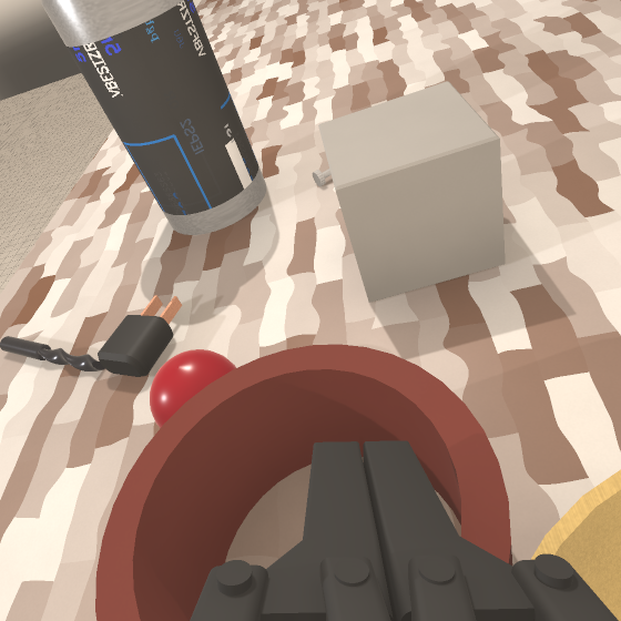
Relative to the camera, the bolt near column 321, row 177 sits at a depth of 30cm.
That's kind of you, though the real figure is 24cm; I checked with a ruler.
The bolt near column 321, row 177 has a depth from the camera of 24cm.
